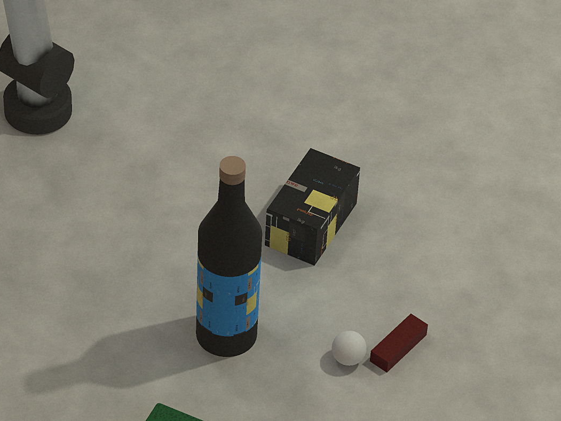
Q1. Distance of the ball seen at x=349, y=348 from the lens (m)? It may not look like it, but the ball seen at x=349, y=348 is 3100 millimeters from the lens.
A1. The stated value is 3.1 m.

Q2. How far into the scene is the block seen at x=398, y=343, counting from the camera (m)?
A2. 3.13 m from the camera.

